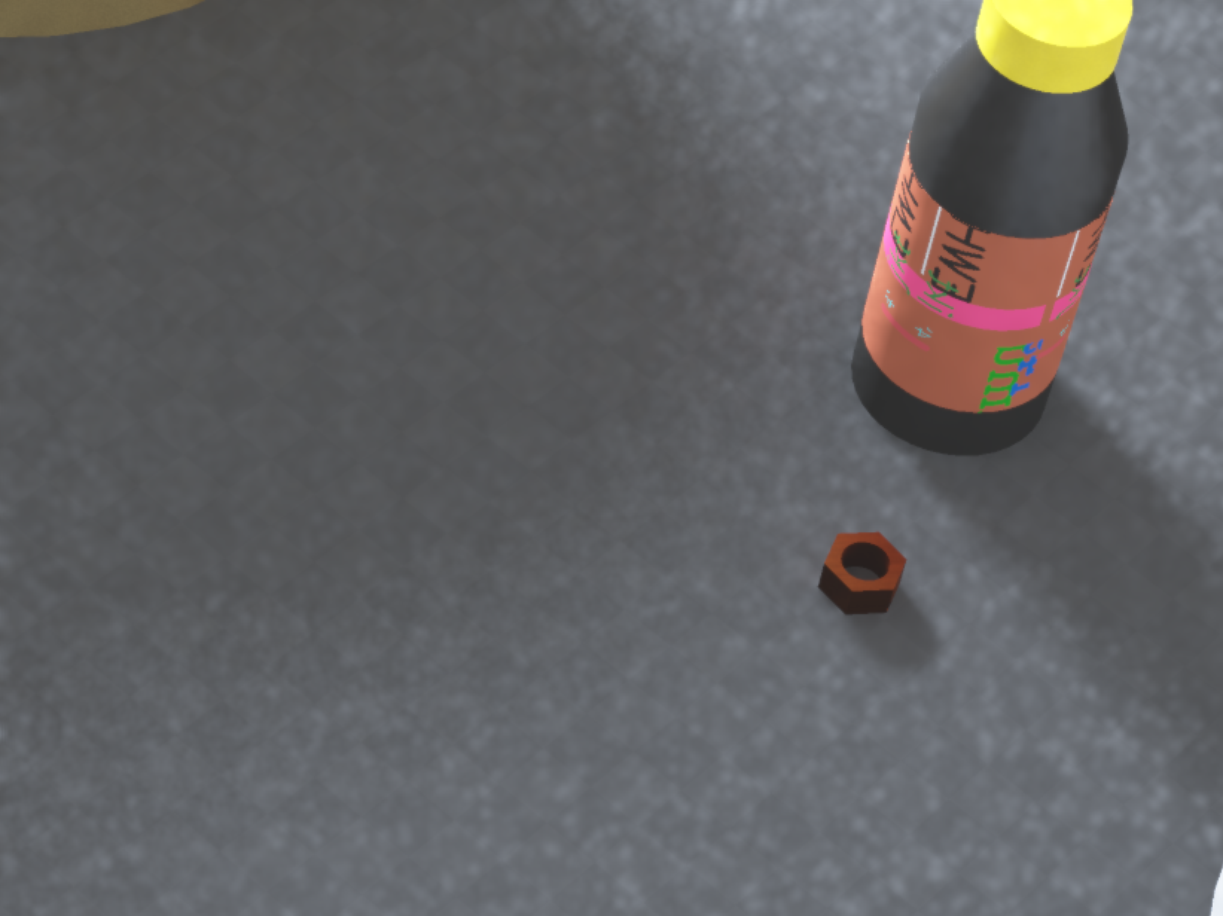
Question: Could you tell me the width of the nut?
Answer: 1.6 cm.

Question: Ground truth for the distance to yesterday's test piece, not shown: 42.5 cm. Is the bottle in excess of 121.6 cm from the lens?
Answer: No.

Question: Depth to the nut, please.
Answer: 83.8 cm.

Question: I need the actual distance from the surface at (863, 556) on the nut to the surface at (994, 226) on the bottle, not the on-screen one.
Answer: 7.9 cm.

